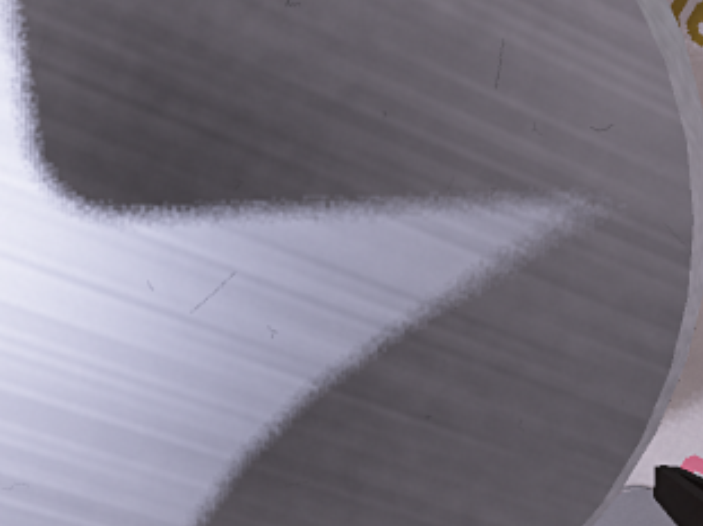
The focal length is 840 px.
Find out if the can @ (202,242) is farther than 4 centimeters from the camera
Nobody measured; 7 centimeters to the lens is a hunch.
Yes.

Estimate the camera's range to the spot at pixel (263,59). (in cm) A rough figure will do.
Approximately 5 centimeters.

